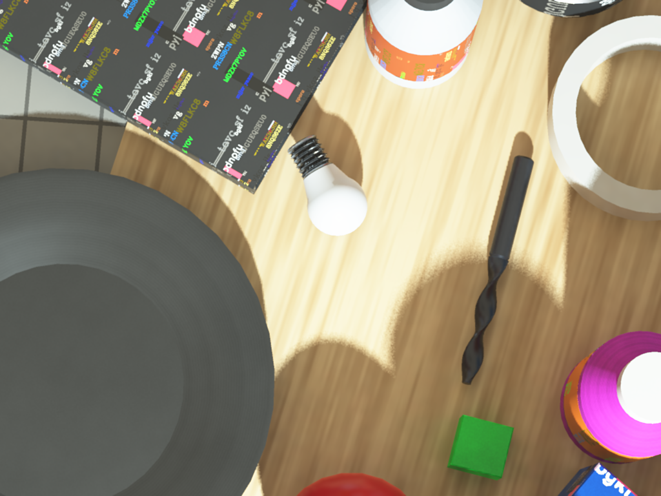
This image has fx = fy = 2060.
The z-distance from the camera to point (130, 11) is 102 centimeters.
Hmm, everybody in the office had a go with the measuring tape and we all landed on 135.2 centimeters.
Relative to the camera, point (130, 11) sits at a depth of 135.2 centimeters.
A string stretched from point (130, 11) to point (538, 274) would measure 31.8 centimeters.
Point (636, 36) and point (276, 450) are 35.6 centimeters apart.
